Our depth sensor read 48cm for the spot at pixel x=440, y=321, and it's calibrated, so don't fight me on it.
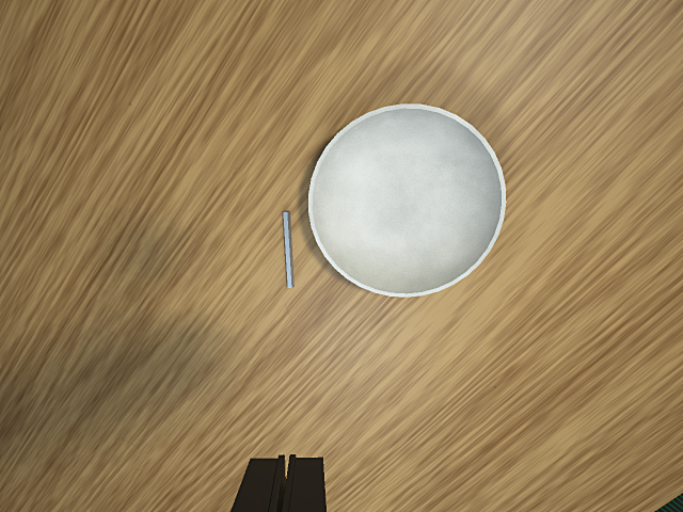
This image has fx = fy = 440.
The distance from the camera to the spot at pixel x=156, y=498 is 60.1cm.
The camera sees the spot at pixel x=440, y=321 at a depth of 48cm.
